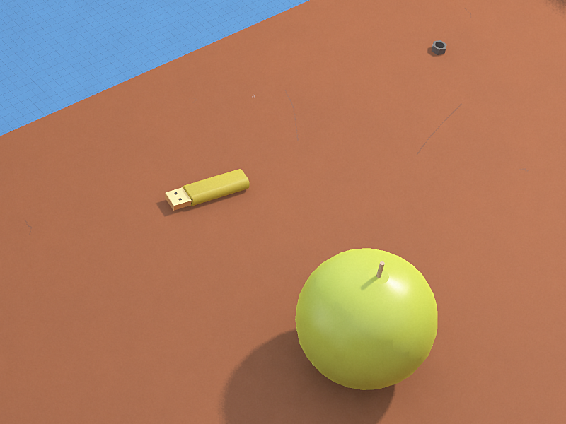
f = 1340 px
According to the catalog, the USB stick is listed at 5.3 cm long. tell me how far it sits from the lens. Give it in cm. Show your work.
Physical span = 5.3 cm, as given
Edges: (168, 201), (247, 177)
Apparent span = √((247 − 168)² + (201 − 177)²) = 83 px
Distance = focal length × physical span / apparent span = 1340 × 5.3 / 83 = 85.6 cm
